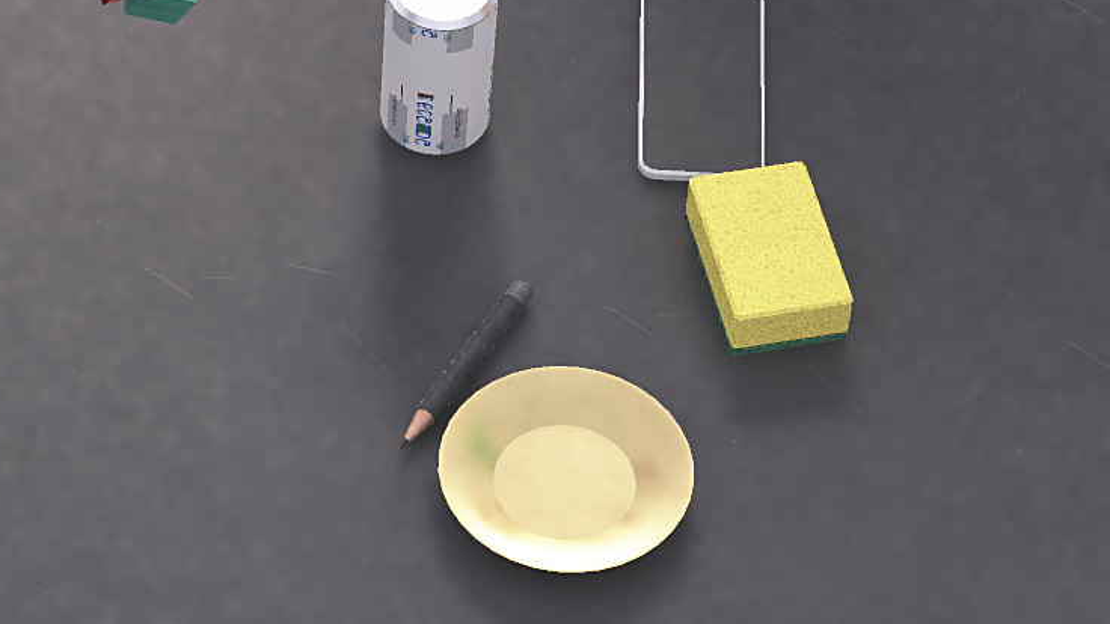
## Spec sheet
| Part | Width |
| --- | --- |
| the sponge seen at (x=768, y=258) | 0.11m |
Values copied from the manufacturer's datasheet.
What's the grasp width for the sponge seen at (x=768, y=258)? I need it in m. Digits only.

0.11

